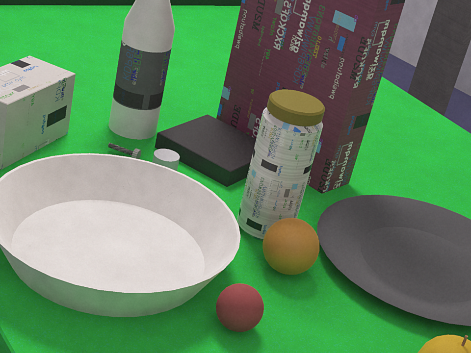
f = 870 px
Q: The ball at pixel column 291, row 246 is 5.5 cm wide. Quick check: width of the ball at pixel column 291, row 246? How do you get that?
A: Real span = 5.5 cm (as stated)
No estimate is needed, so the answer is 5.5 cm.
